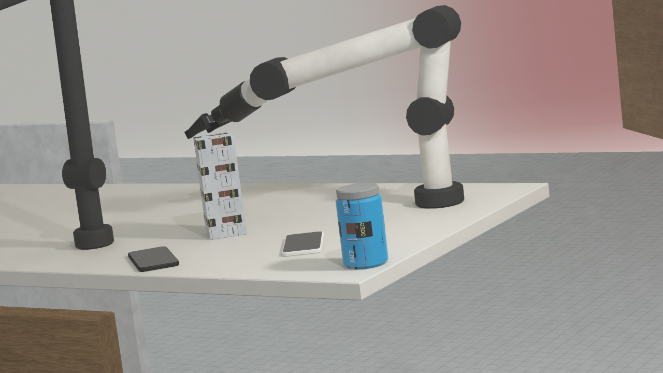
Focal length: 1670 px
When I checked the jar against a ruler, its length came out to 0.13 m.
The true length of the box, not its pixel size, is 0.18 m.
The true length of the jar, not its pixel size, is 0.13 m.
